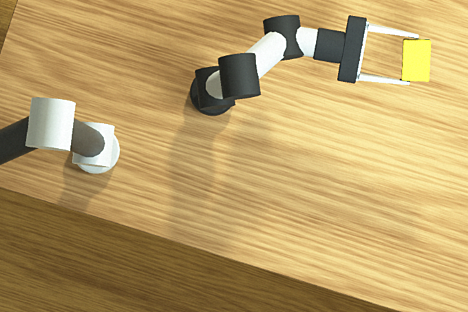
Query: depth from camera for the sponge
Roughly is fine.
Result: 267 centimetres
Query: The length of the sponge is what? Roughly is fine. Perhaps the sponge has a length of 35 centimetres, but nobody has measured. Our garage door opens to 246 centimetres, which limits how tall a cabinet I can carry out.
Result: 9 centimetres
